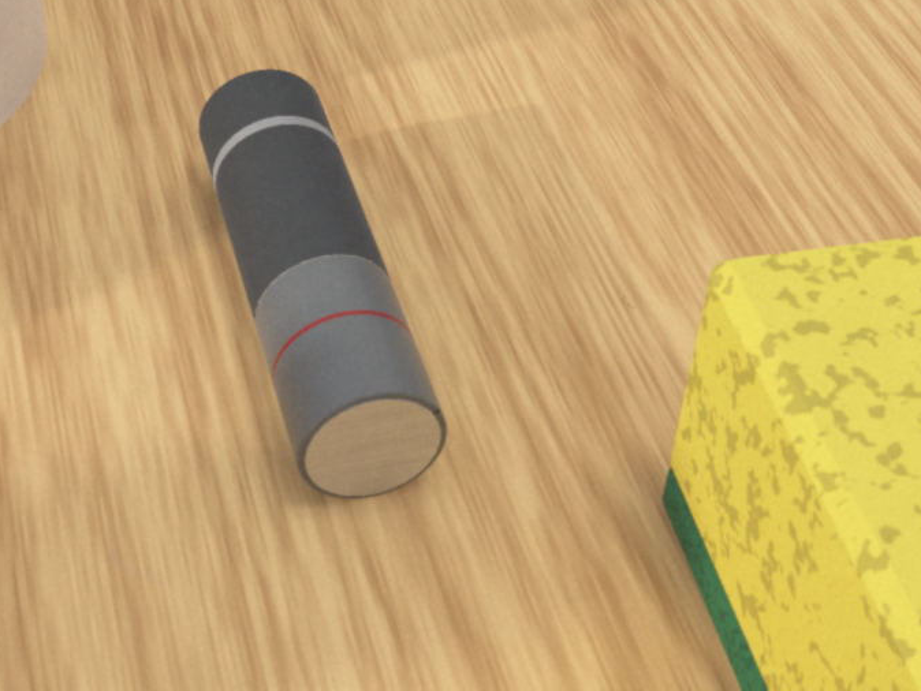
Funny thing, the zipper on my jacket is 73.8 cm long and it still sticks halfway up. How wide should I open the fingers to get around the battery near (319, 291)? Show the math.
Depth ~ 21.3 cm
Edges: (250, 305), (382, 260)
Size in pixels = sqrt((382 - 250)**2 + (305 - 260)**2) = 139 px
Focal length ~ 1690 px
Physical size = depth * size in pixels / focal length = 21.3 * 139 / 1690 = 1.8 cm
